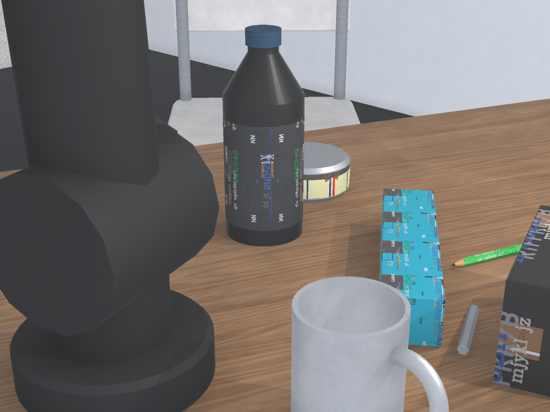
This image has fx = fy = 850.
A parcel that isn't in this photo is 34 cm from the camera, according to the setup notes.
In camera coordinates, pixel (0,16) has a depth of 409 cm.
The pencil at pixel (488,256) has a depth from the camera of 71 cm.
